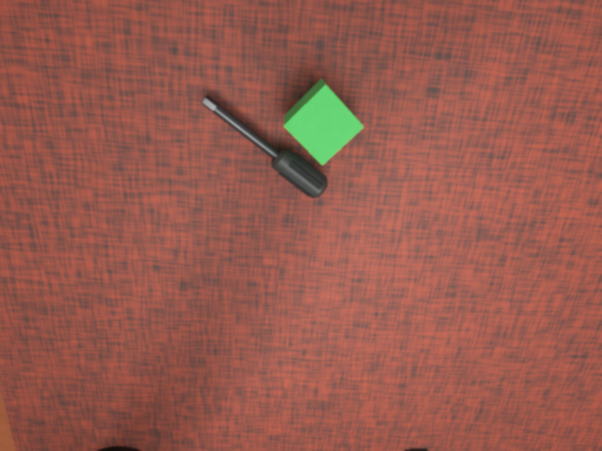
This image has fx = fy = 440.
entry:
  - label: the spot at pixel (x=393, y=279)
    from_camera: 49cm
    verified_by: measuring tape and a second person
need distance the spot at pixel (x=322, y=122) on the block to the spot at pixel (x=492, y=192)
20.2cm
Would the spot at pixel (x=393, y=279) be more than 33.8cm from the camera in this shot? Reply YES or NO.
YES
